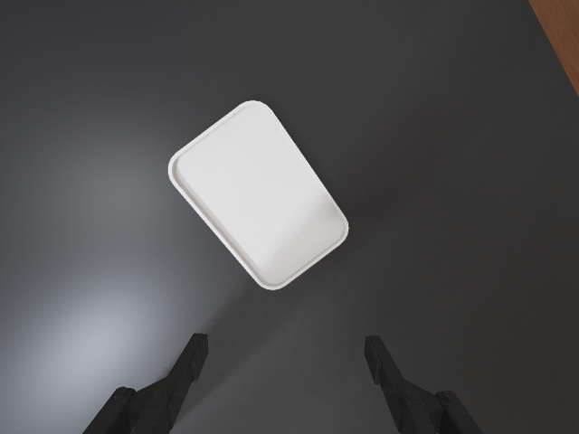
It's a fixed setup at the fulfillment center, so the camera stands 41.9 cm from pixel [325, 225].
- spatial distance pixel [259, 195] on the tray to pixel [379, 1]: 30.7 cm
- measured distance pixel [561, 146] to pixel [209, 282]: 60.5 cm
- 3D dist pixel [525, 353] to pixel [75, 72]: 85.6 cm
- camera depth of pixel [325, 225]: 41.9 cm
